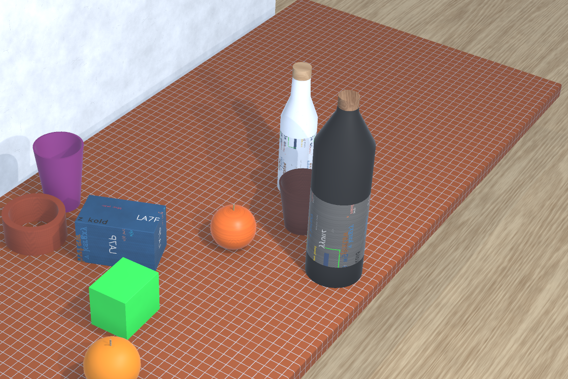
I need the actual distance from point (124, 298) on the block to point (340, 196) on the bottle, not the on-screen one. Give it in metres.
Estimated: 0.33 metres.
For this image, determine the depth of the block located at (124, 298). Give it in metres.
Somewhere near 1.57 metres.
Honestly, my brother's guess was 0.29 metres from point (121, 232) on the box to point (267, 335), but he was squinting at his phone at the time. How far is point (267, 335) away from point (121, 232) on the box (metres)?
Looks like 0.27 metres.
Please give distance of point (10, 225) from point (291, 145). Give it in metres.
Looks like 0.46 metres.
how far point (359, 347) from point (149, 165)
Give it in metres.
Close to 0.79 metres.
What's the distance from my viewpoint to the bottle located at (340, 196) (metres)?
Somewhere near 1.61 metres.
